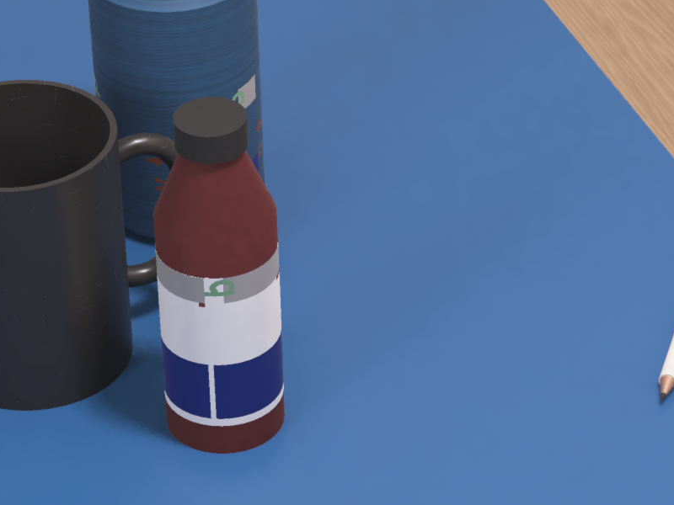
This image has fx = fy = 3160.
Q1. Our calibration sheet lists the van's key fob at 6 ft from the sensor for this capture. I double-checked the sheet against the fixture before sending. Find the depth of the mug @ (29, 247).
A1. 4.3 ft

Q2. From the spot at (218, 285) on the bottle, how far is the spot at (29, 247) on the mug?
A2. 0.3 ft

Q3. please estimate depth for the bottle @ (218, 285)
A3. 4.2 ft

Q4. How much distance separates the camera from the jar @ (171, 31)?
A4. 4.6 ft

